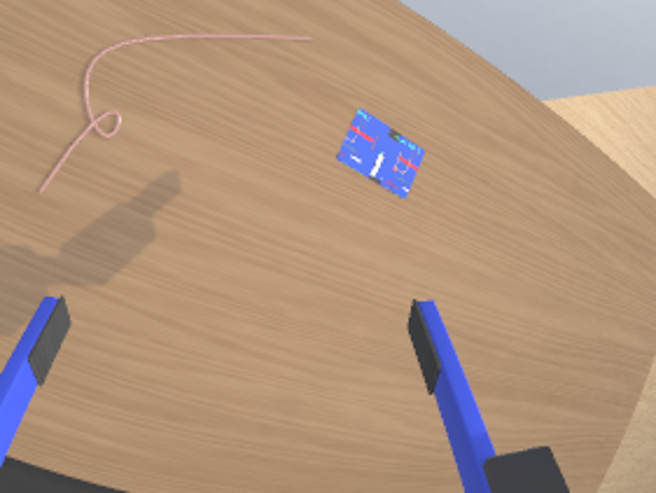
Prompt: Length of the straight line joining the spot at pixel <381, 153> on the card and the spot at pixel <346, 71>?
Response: ~84 millimetres

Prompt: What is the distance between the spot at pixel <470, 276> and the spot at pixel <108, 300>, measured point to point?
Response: Straight line: 369 millimetres.

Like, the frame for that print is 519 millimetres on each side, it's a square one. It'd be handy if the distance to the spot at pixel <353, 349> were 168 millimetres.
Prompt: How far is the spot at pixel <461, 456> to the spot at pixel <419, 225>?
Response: Somewhere around 398 millimetres.

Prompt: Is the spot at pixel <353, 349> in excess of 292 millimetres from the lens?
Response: Yep.

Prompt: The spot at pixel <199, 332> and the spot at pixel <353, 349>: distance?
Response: They're about 153 millimetres apart.

